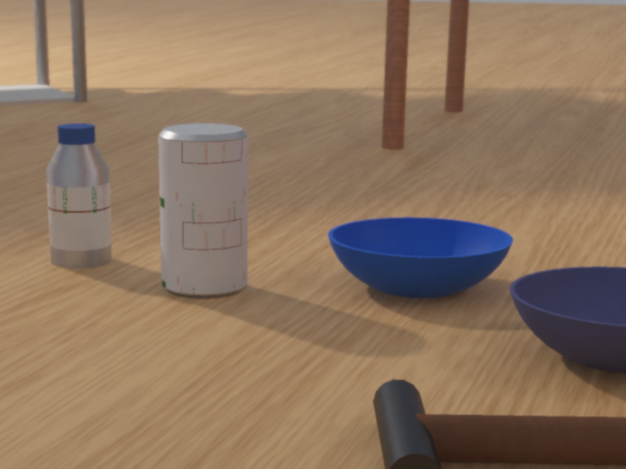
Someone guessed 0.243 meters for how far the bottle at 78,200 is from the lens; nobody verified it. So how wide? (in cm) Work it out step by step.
Distance from the camera ≈ 106.7 cm
Opposite edges: (48, 197), (109, 195)
Size in pixels = √((109 − 48)² + (197 − 195)²) = 61 px
Focal length ≈ 1320 px
True size = distance from the camera × size in pixels ÷ focal length = 106.7 × 61 ÷ 1320 = 4.9 cm
